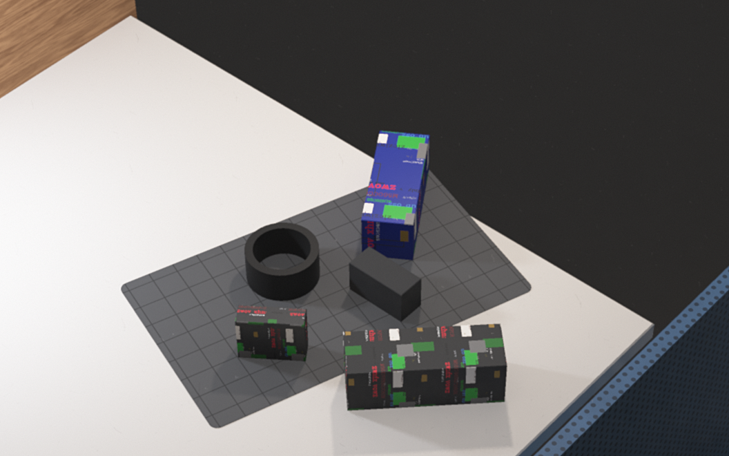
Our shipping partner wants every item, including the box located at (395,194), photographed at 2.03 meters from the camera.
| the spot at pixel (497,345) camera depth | 2.19 meters |
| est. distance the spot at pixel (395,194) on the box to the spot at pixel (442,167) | 1.22 meters |
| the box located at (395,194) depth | 2.39 meters |
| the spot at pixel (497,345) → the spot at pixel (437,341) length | 0.07 meters |
